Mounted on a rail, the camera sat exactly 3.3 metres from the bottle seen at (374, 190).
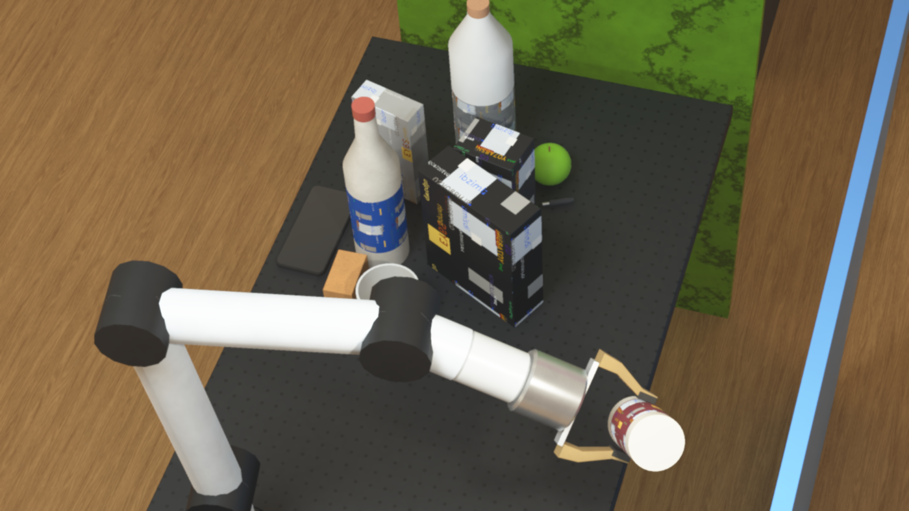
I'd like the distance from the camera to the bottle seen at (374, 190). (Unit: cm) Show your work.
Distance from the camera ~ 330.0 cm, as given
Answer: 330.0 cm
